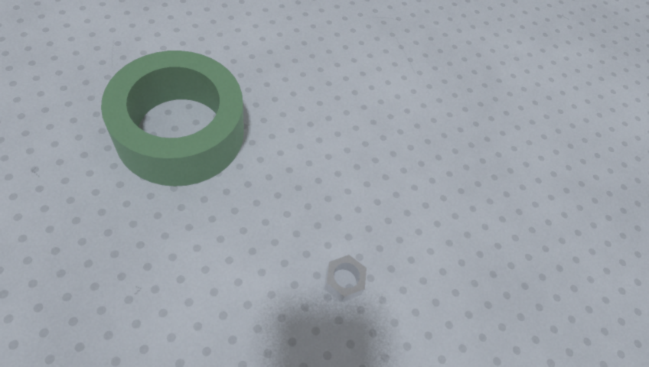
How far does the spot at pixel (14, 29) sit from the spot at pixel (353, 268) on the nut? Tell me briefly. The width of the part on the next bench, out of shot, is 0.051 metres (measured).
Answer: Just about 0.172 metres.
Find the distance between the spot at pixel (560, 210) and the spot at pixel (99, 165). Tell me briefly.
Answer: I'd say 0.177 metres.
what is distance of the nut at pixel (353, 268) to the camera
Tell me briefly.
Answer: The camera is 0.168 metres from the nut at pixel (353, 268).
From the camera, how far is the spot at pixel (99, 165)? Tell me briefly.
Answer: I'd estimate 0.18 metres.
